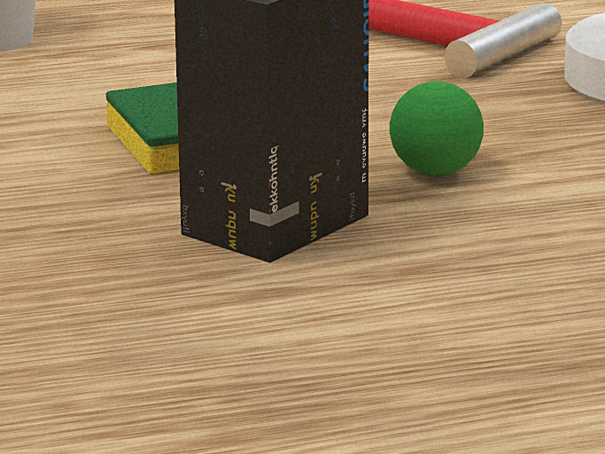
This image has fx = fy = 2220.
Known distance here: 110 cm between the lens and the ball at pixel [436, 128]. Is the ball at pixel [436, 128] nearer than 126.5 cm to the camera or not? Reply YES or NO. YES
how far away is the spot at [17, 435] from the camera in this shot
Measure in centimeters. 87.1 cm
